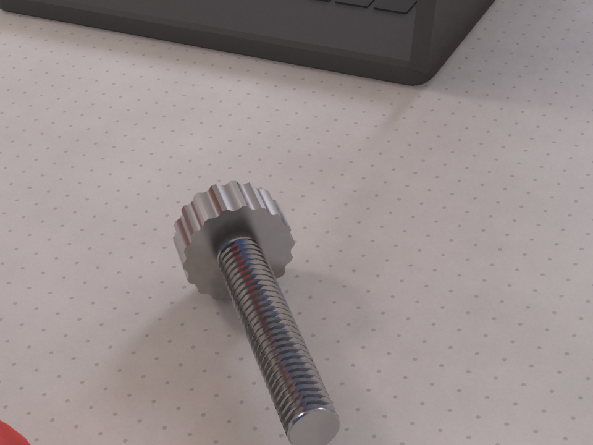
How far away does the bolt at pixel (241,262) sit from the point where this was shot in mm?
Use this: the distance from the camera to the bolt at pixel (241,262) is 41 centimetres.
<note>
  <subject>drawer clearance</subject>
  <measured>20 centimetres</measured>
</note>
410 mm.
